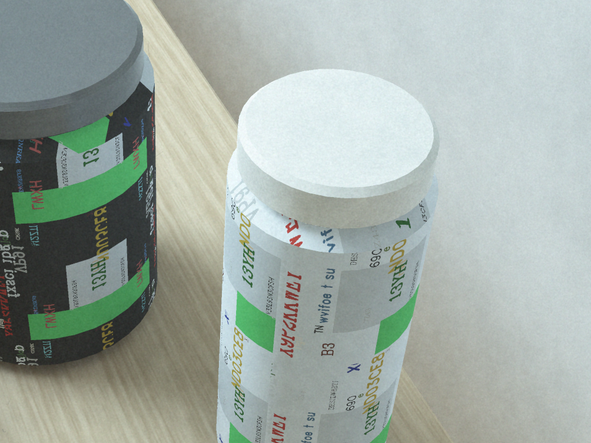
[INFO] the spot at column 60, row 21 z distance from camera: 15.3 in
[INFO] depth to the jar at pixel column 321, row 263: 12.5 in
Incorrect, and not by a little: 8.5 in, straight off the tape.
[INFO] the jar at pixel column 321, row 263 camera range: 8.5 in
